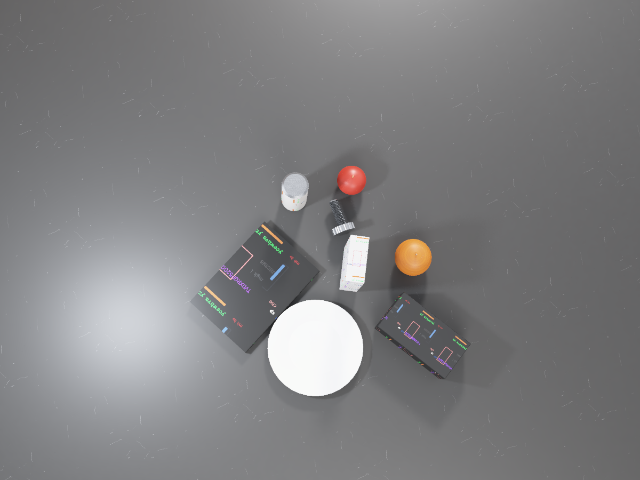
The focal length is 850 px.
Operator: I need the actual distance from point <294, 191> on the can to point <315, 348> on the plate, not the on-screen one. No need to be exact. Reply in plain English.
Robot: Roughly 0.3 m.
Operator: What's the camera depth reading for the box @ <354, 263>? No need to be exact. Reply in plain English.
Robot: It's roughly 1.6 m from the lens.
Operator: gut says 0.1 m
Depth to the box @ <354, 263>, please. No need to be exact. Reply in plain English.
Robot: I'd estimate 1.6 m.
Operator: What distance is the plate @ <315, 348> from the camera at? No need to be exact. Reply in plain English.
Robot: It's roughly 1.7 m from the lens.
